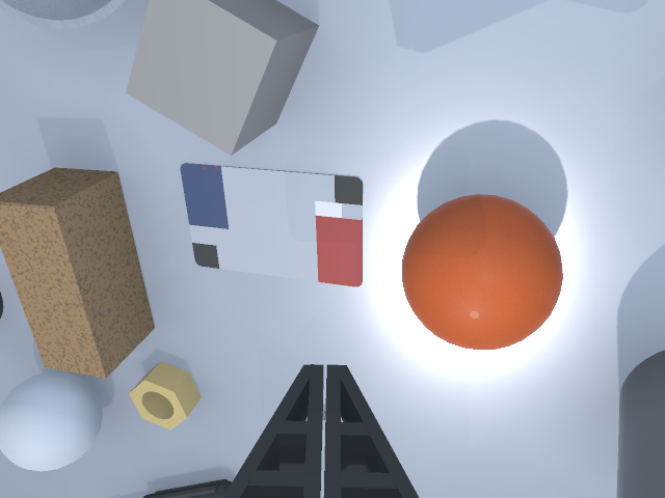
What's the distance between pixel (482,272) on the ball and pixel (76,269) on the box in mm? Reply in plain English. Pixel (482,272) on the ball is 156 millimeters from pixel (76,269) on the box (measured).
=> I get 156 millimeters.
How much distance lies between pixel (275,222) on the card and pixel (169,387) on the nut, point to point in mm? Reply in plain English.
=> It comes to 108 millimeters.
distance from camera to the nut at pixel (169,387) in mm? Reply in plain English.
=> That's 269 millimeters.
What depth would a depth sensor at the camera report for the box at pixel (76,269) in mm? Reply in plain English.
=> 215 millimeters from the camera.
